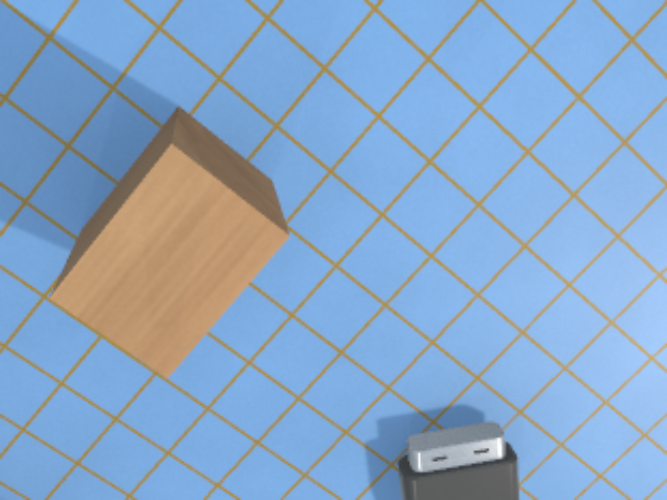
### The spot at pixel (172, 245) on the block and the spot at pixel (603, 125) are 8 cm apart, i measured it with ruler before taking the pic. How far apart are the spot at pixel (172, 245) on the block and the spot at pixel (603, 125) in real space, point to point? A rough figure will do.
It comes to 8 cm.

